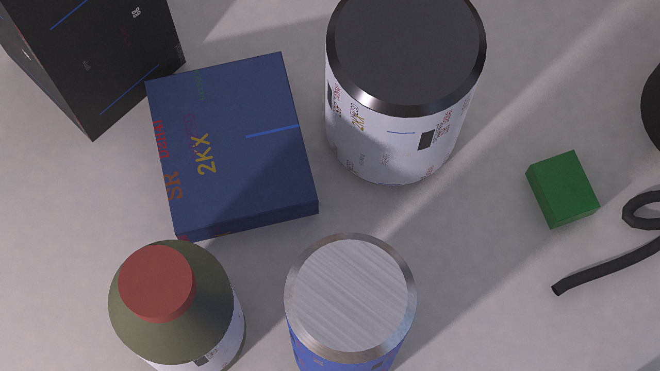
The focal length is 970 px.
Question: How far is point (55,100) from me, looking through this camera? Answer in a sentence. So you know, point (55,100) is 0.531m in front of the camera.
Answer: The depth is 0.531m.

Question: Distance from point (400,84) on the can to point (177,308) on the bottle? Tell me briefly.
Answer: Straight line: 0.141m.

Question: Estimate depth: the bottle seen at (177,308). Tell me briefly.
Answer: Depth: 0.389m.

